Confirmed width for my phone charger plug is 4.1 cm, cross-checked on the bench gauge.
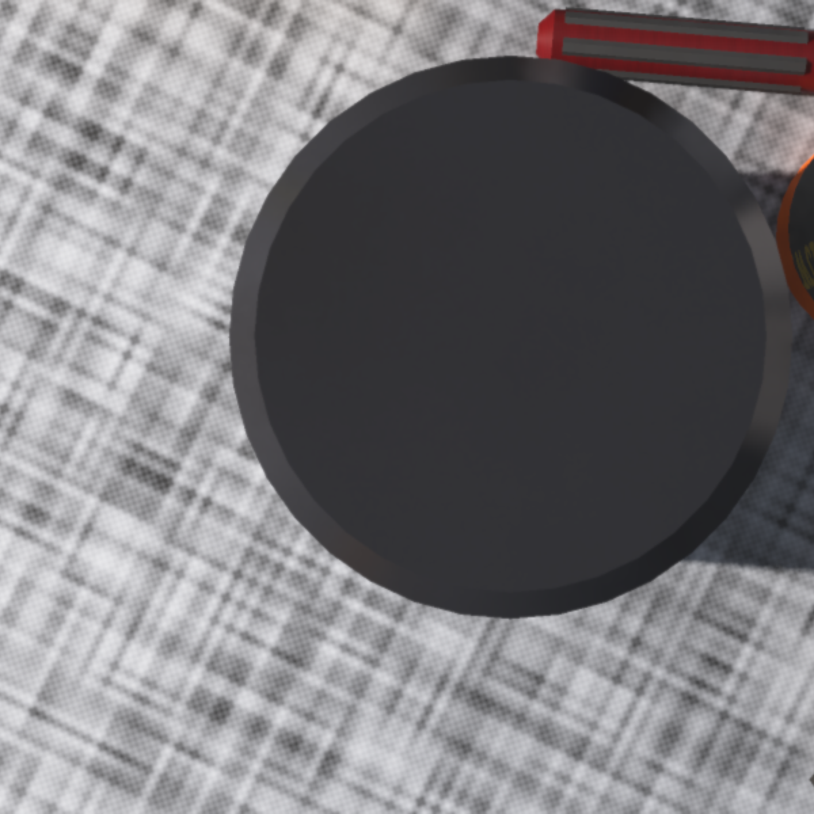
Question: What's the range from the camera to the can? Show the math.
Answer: Physical span ≈ 7.3 cm
Endpoints: (312, 535), (708, 139)
Span in the image = √((708 - 312)² + (535 - 139)²) = 560 px
Focal length ≈ 1600 px
Depth = focal length · physical span / span in the image = 1600 · 7.3 / 560 = 20.9 cm
